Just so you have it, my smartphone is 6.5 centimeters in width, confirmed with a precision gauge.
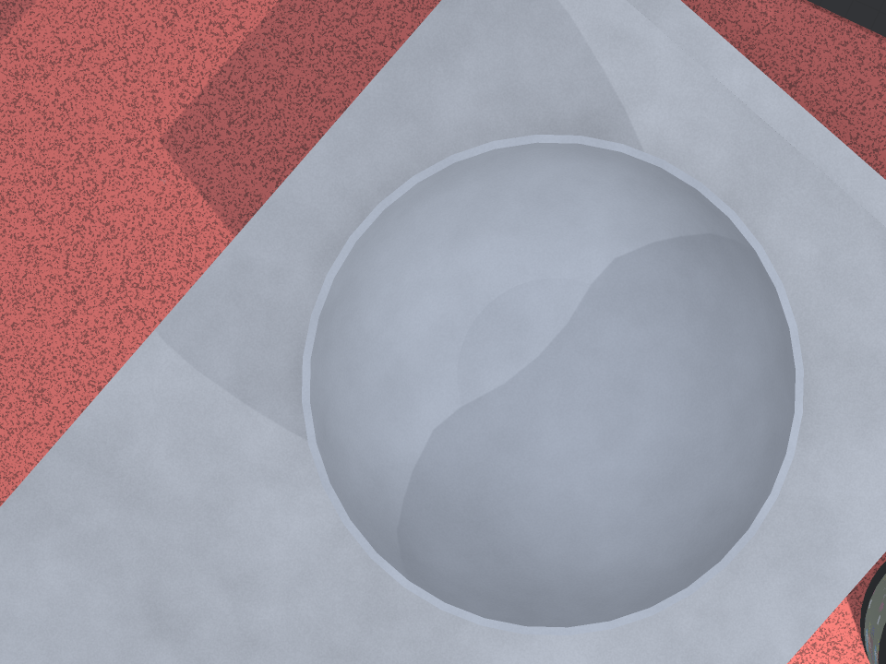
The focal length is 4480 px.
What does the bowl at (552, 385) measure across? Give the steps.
Depth: about 164.0 cm
Edge pixels: (315, 464), (789, 306)
Span in pixels = sqrt((789 - 315)^2 + (464 - 306)^2) = 500 px
Physical span = depth * span in pixels / focal length = 164.0 * 500 / 4480 = 18.3 cm
